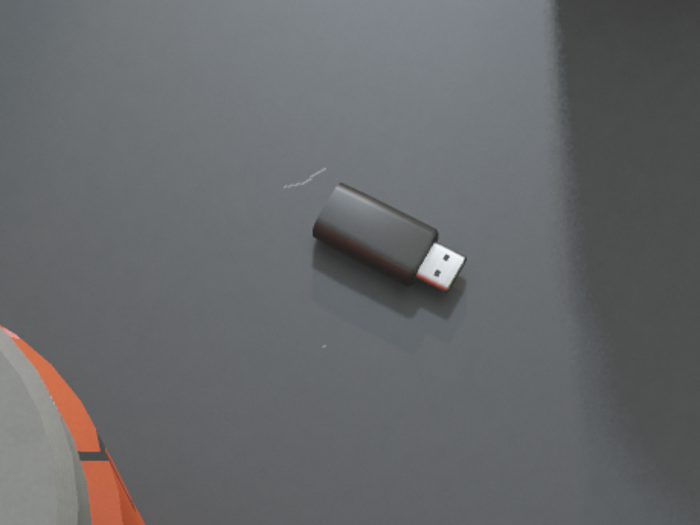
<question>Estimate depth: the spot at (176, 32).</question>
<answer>0.414 m.</answer>
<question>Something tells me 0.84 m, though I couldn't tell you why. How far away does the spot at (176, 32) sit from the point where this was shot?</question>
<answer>0.414 m.</answer>
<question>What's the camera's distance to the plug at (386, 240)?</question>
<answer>0.388 m.</answer>
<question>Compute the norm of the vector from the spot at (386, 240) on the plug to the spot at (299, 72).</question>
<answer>0.044 m.</answer>
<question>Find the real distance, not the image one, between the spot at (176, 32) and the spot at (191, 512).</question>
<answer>0.099 m.</answer>
